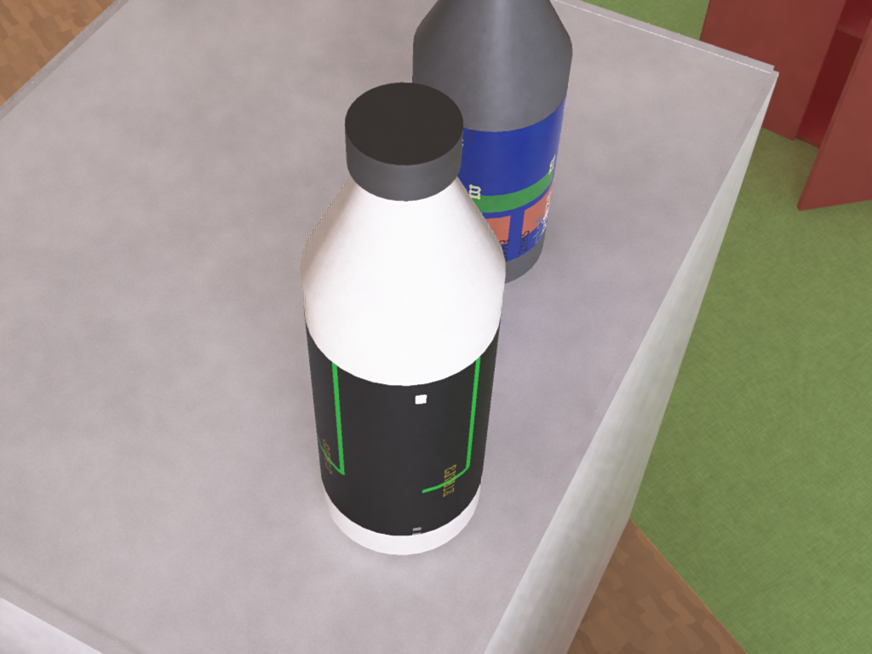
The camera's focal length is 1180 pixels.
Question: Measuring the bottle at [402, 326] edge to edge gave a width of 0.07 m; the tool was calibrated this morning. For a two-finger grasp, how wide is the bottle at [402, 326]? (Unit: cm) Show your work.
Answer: True span = 7.0 cm (as stated)
No estimate is needed, so the answer is 7.0 cm.
